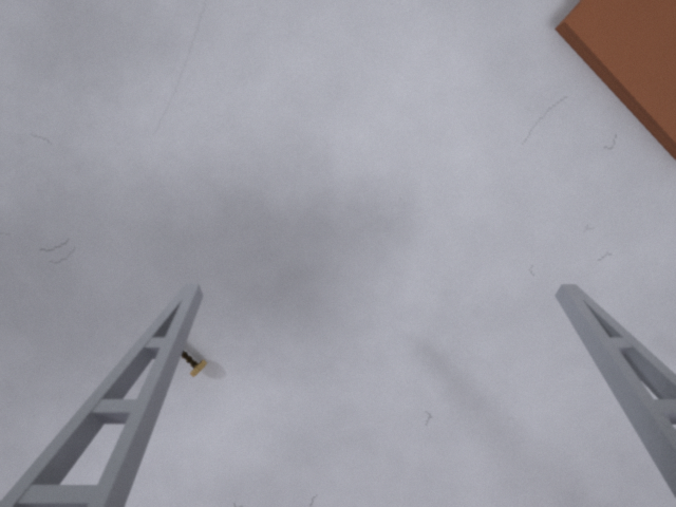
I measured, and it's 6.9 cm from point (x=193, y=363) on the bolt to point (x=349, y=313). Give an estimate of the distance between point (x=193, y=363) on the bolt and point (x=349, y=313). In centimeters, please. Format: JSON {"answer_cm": 6.9}
